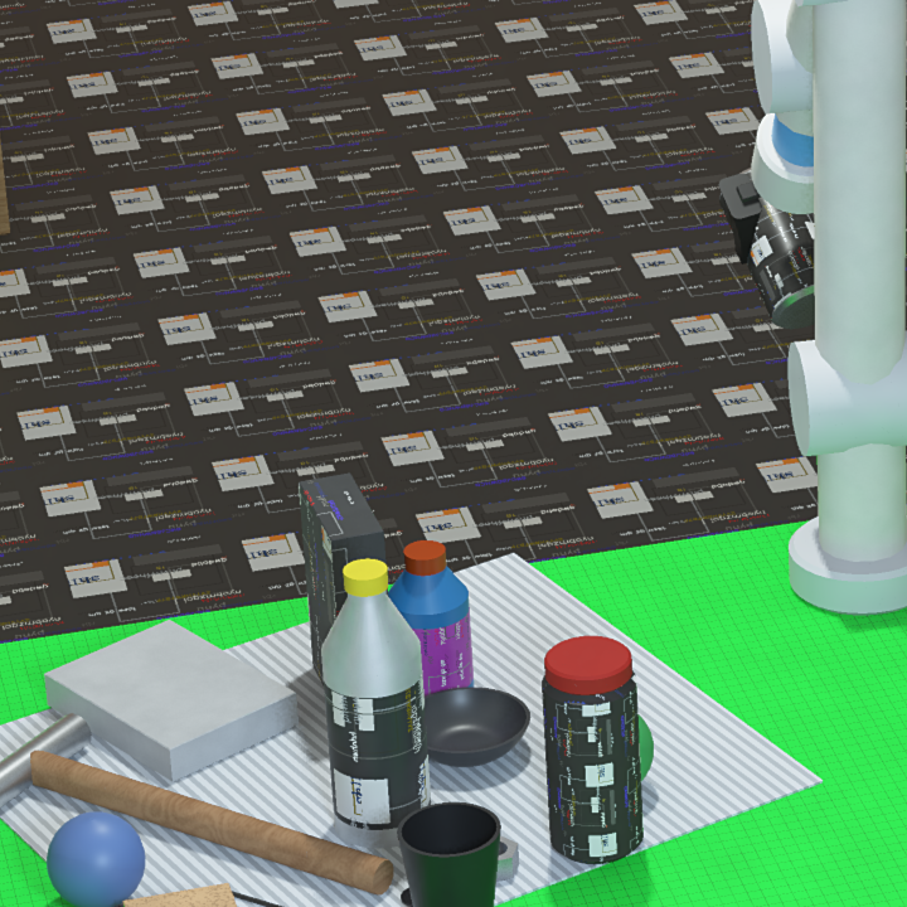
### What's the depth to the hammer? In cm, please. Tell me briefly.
About 343 cm.

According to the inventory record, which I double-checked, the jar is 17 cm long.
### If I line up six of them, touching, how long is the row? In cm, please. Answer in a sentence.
That comes to 102 cm.

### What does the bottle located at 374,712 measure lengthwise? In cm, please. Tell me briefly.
22 cm end to end.

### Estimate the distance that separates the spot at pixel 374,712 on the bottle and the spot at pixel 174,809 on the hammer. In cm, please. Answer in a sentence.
I get 18 cm.

